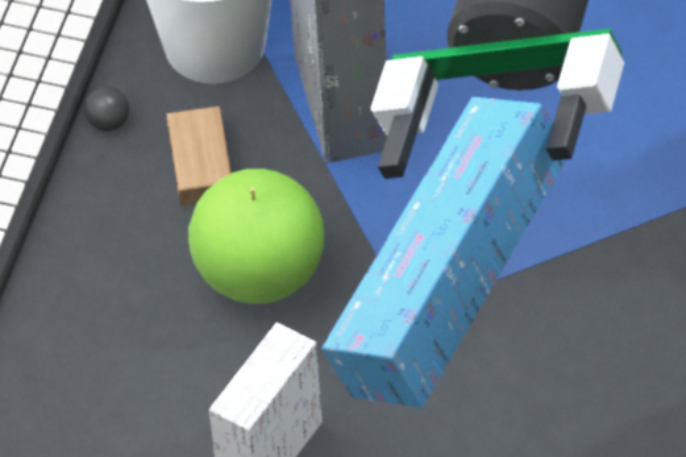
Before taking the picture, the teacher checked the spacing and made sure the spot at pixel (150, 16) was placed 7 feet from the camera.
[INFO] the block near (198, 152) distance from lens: 7 feet
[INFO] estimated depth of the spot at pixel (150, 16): 7 feet
